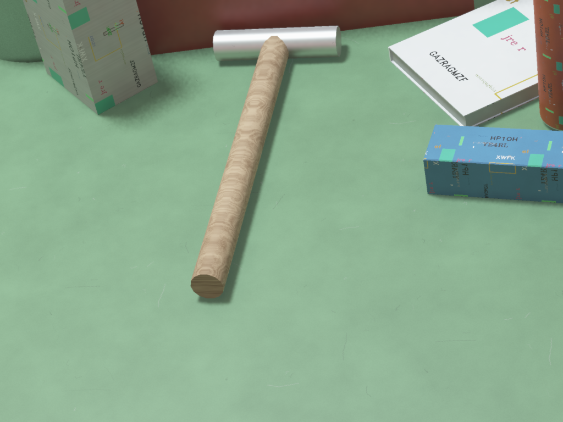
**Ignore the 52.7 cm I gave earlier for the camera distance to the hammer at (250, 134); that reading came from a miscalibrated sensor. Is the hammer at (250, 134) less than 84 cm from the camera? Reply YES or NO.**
NO

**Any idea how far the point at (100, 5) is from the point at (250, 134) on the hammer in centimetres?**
Approximately 17.3 cm

